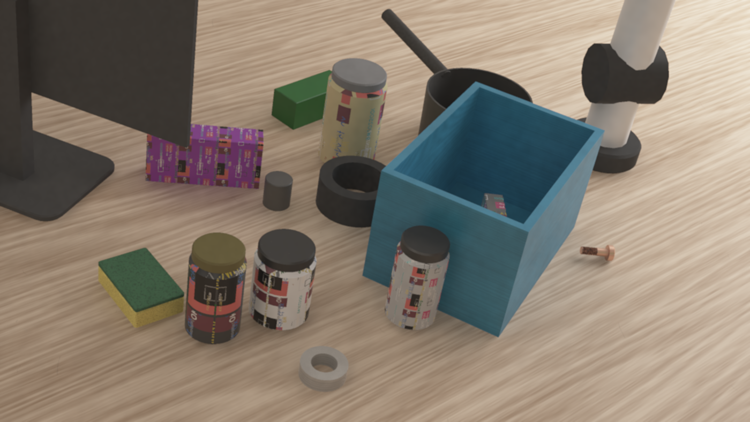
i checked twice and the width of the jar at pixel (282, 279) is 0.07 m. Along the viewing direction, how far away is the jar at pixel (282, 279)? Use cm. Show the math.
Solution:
Actual size = 7.0 cm (from the question)
Opposite edges: (252, 275), (313, 284)
Size in the image = sqrt((313 - 252)^2 + (284 - 275)^2) = 62 px
Focal length ≈ 1100 px
Depth = focal length * actual size / size in the image = 1100 * 7.0 / 62 = 124.2 cm
